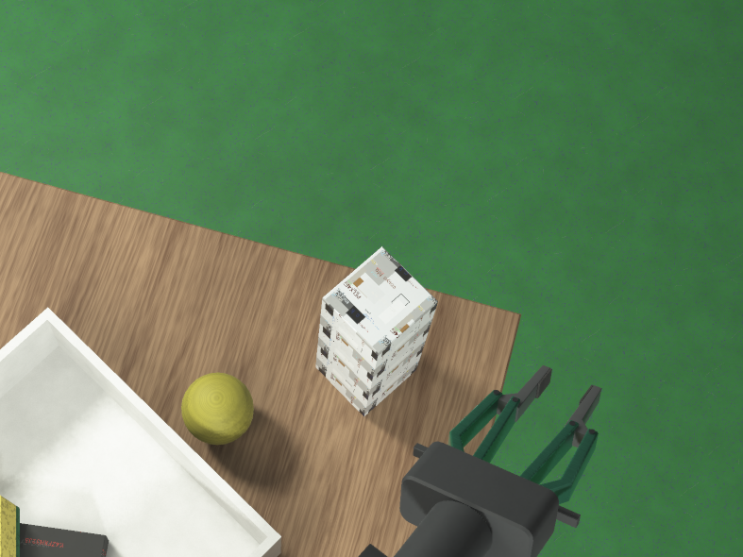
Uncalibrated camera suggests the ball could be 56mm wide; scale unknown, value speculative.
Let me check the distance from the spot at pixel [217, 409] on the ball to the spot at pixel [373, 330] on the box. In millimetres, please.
180mm
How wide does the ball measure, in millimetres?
65mm
